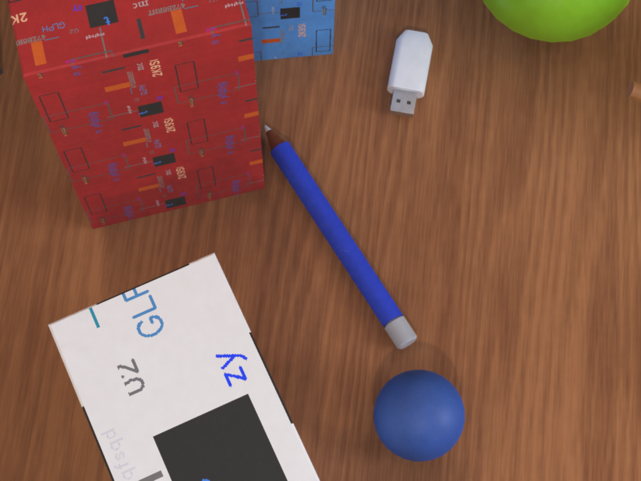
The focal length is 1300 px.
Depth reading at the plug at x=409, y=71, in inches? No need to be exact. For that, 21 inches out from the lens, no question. 21 inches
